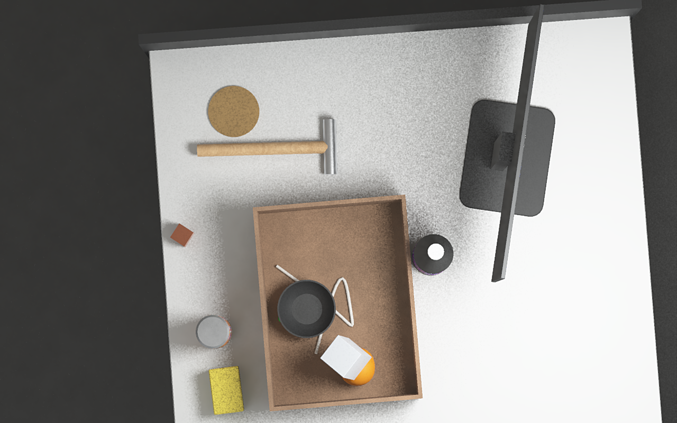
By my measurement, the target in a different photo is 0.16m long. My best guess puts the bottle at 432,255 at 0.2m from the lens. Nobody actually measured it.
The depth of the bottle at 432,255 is 4.81m.
